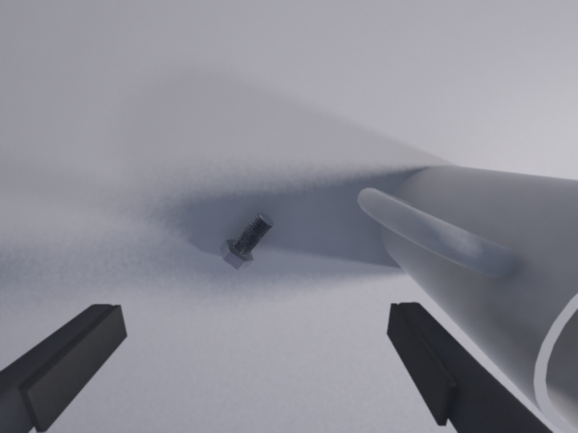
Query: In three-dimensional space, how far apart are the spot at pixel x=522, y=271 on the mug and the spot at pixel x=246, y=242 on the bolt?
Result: about 11.8 cm
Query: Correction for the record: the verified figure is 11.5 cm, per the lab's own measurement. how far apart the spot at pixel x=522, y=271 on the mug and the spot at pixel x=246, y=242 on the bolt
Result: 11.5 cm
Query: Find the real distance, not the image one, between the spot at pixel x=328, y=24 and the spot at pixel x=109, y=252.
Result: about 18.6 cm
